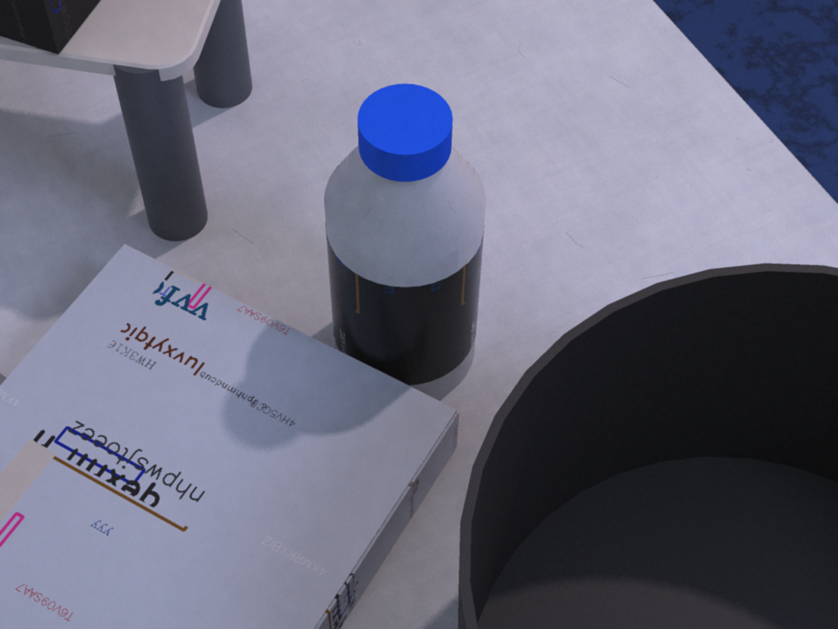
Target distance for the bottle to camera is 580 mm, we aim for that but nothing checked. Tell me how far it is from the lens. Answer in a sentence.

It's about 456 mm away.

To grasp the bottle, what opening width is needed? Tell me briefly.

About 53 mm across.

